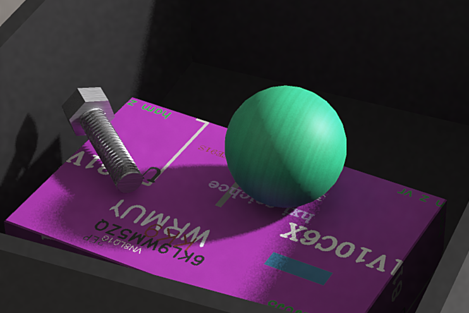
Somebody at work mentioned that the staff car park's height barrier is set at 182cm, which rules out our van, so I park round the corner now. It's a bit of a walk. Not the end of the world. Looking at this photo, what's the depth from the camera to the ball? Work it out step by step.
Actual size ≈ 6.5 cm
Edges: (225, 146), (346, 146)
Apparent size = 346 - 225 = 121 px
Focal length ≈ 1660 px
Depth = focal length · actual size / apparent size = 1660 · 6.5 / 121 = 89.2 cm
